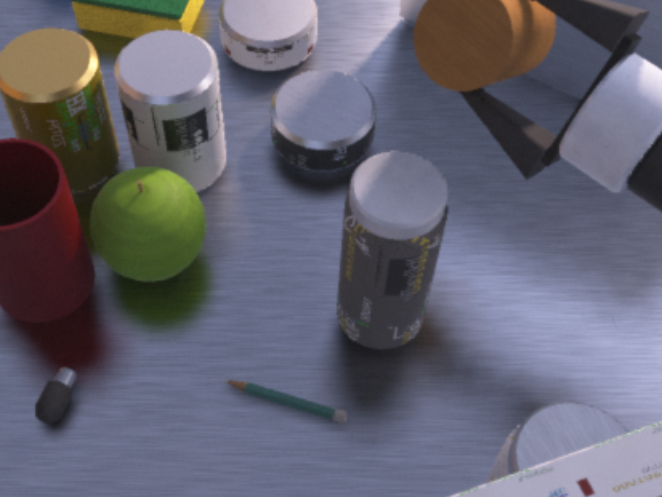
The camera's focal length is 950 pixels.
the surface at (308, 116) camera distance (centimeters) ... 76
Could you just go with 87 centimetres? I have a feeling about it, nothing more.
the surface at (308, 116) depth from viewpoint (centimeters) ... 76
